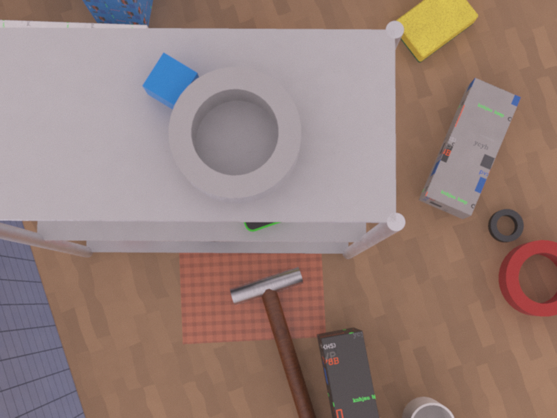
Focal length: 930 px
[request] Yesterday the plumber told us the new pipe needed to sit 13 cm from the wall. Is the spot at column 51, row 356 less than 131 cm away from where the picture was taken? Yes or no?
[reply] No.
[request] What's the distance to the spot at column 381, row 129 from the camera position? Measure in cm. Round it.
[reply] 86 cm.
